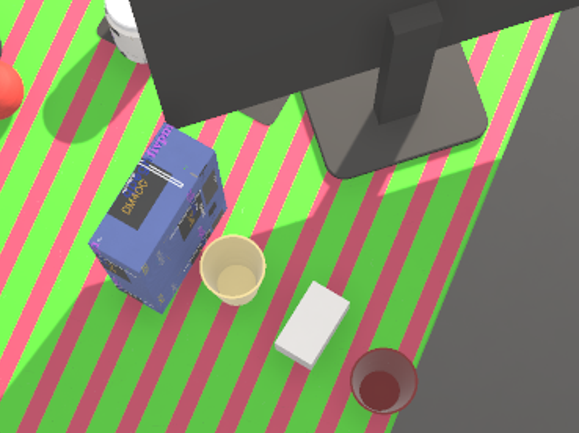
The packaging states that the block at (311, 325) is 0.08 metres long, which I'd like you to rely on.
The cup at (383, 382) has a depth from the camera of 1.26 metres.
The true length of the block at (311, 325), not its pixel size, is 0.08 metres.
